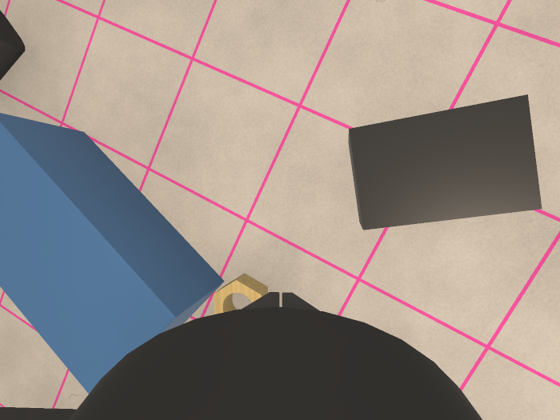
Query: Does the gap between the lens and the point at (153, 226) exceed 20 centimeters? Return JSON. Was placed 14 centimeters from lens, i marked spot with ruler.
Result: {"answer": false}
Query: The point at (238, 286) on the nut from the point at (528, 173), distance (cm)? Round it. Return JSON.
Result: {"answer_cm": 11}
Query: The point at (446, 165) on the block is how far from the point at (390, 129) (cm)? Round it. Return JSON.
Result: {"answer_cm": 2}
